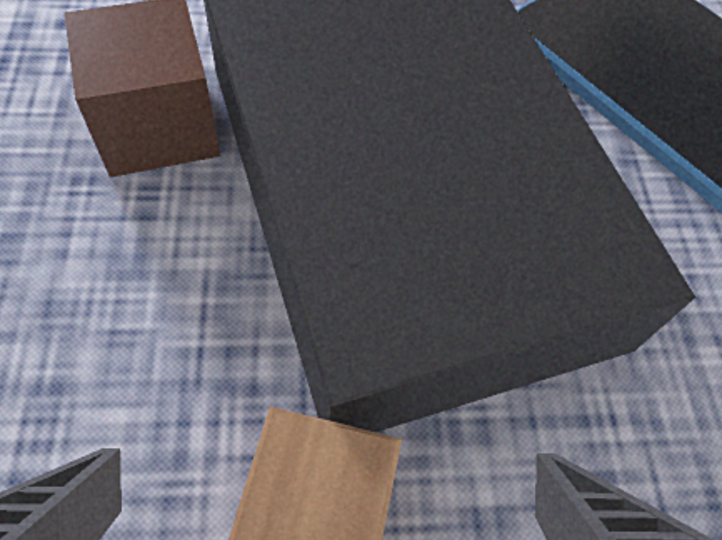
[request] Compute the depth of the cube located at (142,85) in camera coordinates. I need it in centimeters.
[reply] 19 cm.
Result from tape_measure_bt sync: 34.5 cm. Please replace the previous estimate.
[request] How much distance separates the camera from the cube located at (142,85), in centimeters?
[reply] 34.5 cm.
